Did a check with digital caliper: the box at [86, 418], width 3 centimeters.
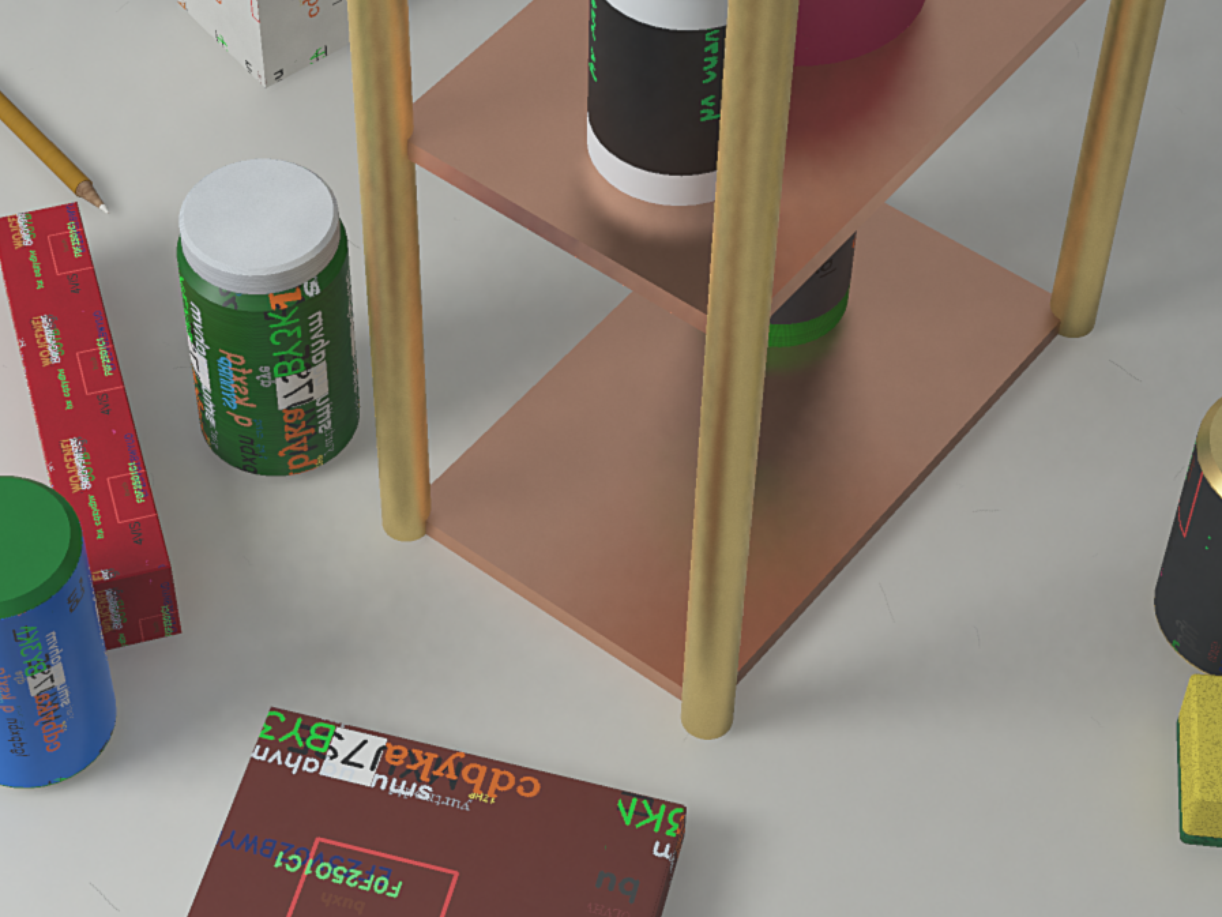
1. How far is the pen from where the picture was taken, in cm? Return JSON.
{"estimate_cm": 107.9}
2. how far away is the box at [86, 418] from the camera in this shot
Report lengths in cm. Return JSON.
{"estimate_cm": 95.7}
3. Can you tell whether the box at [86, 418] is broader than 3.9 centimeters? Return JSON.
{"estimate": false}
